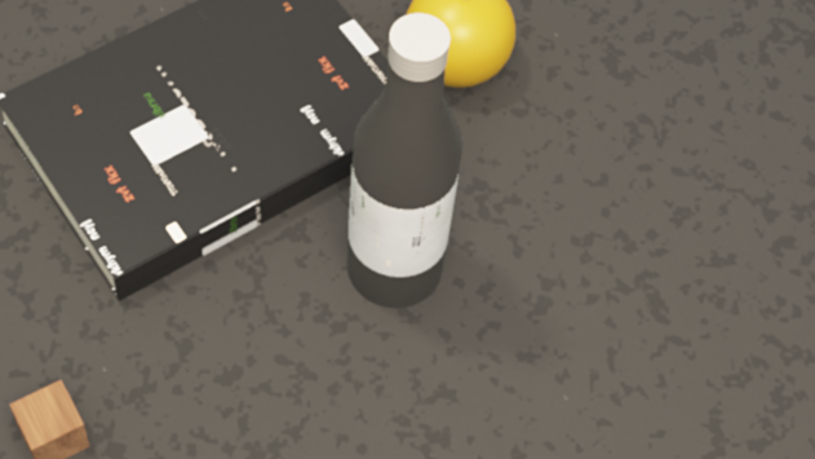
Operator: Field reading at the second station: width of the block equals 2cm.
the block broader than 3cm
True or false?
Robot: false
